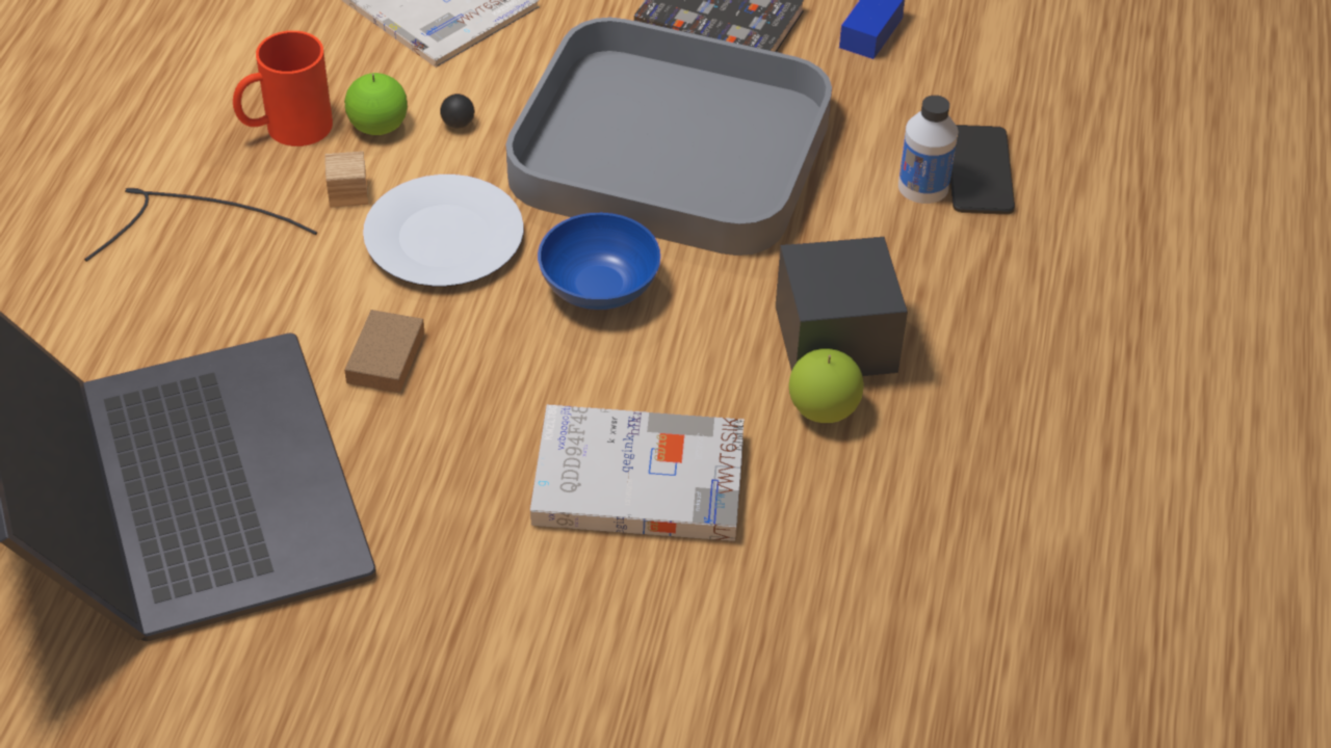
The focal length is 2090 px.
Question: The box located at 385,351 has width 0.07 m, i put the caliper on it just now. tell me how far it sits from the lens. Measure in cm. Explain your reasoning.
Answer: Real size = 7.0 cm, as given
Edges: (357, 339), (412, 362)
Size in the image = √((412 - 357)² + (362 - 339)²) = 60 px
Depth = focal length × real size / size in the image = 2090 × 7.0 / 60 = 243.8 cm
